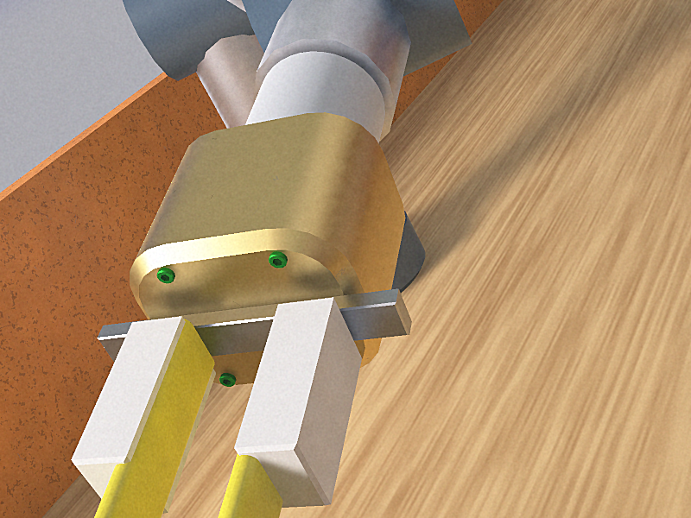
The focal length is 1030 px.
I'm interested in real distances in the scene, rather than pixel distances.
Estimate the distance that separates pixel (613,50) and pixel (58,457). 521 mm
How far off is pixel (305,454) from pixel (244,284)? 61 mm
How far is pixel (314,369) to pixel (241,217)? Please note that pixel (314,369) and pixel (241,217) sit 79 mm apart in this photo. 79 mm
